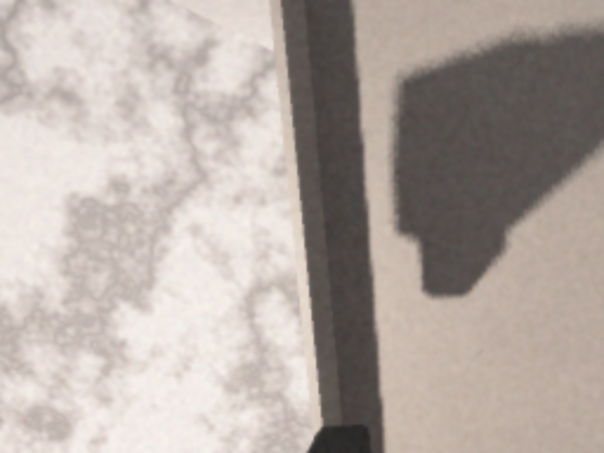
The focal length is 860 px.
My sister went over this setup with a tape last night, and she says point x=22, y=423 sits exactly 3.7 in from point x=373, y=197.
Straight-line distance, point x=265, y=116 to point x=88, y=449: 3.4 in.
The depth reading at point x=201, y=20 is 6.6 in.
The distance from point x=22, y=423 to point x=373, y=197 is 3.7 in.
